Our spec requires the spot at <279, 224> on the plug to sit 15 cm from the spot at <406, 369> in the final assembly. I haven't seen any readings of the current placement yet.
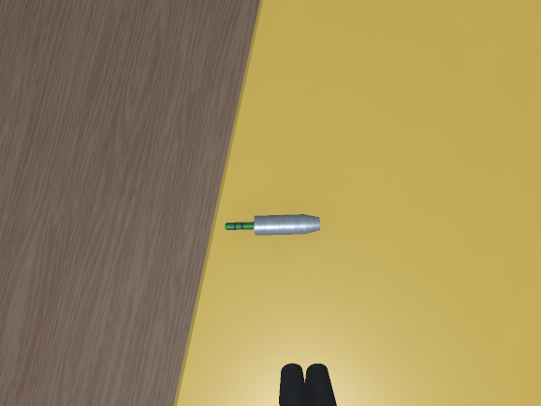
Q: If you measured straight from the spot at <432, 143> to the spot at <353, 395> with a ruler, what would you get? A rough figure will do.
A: 12 cm or so.
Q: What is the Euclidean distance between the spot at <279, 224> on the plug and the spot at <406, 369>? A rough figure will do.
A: Approximately 8 cm.
